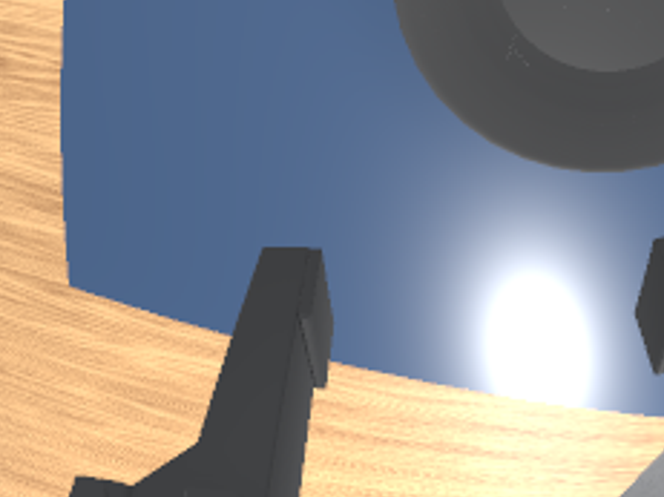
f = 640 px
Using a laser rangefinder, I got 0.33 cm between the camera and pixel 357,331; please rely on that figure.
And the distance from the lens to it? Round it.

That 0.33 cm doesn't fit this picture. I'd estimate 0.33m.

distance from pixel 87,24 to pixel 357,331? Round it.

0.2m

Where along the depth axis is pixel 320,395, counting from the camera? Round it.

0.38m

